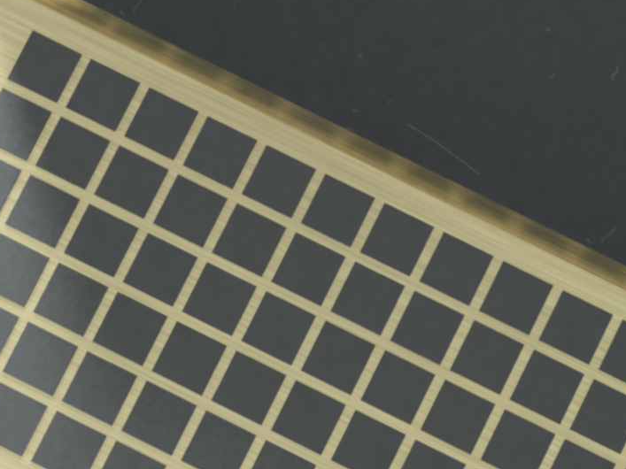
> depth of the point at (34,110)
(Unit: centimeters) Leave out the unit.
56.7
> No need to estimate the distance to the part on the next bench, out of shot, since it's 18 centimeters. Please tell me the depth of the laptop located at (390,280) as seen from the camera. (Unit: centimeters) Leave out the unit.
55.8
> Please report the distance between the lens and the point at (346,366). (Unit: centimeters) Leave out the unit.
55.5
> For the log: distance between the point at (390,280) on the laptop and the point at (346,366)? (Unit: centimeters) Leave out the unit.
2.8
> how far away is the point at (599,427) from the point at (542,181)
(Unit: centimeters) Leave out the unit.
7.3
